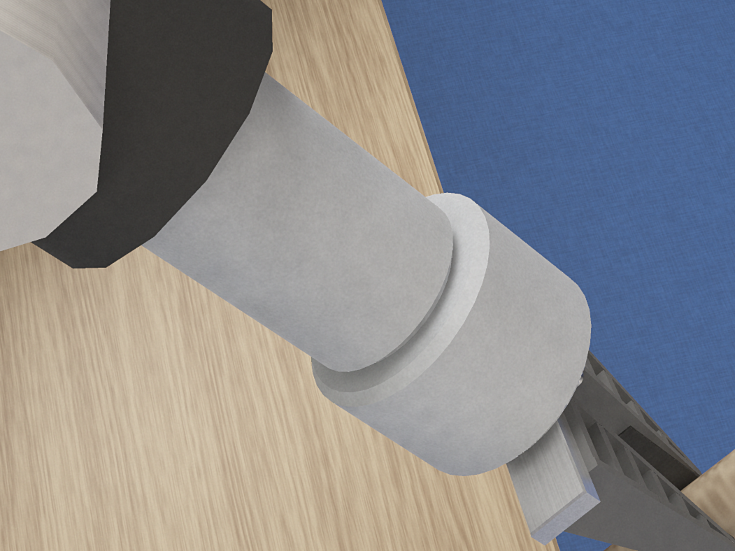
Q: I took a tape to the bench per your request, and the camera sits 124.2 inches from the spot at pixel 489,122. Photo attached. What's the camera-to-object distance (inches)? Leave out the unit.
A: 124.2
